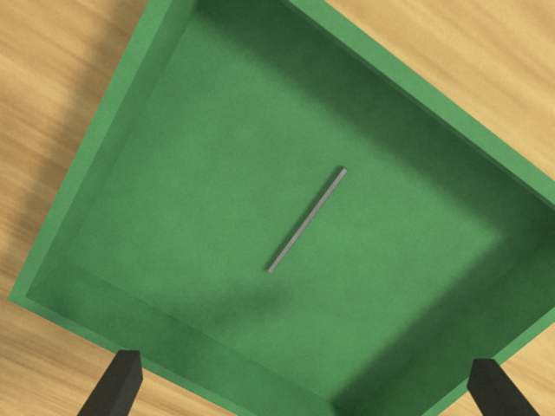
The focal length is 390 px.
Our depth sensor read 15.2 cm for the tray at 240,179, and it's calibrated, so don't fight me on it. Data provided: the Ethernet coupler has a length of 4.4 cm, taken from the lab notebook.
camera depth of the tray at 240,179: 15.2 cm.
